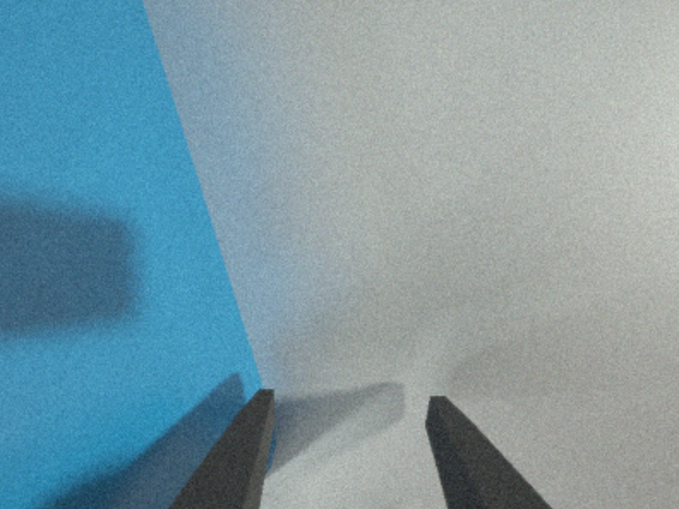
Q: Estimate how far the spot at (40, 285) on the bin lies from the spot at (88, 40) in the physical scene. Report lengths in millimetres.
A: They're about 66mm apart.
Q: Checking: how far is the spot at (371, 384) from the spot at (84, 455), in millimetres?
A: The distance is about 80mm.
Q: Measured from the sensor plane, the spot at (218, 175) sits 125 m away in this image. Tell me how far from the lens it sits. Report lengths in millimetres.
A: That 125 m doesn't fit this picture. I'd estimate 125mm.
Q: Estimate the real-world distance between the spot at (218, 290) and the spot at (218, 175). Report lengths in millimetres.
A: Roughly 38mm.
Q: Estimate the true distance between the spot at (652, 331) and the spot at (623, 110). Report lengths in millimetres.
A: It comes to 54mm.
